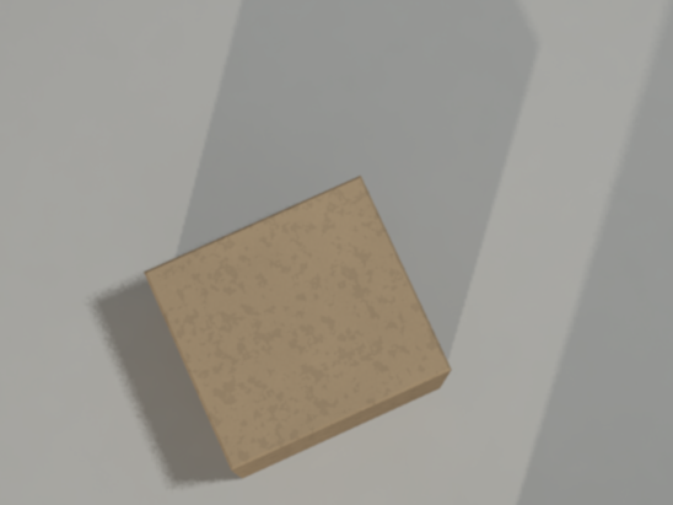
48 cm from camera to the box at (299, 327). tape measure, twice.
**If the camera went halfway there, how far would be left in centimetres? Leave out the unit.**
24

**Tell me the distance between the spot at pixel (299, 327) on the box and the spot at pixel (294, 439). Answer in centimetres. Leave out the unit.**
3.1

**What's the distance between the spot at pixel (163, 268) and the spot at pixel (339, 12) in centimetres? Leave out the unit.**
12.1

